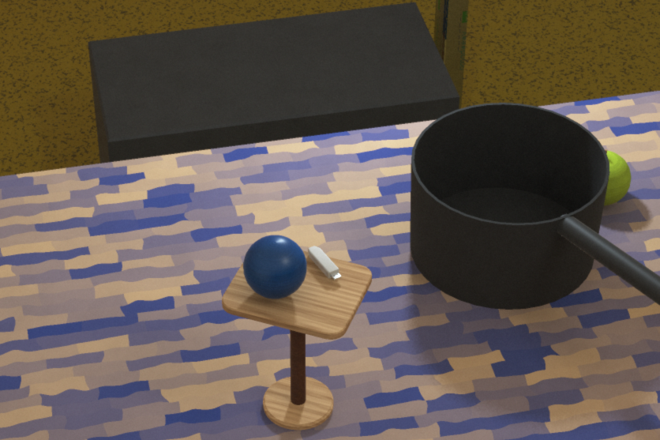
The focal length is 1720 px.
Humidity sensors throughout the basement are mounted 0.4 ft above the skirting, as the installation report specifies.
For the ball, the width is 0.2 ft.
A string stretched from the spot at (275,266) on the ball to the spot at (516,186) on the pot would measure 1.6 ft.
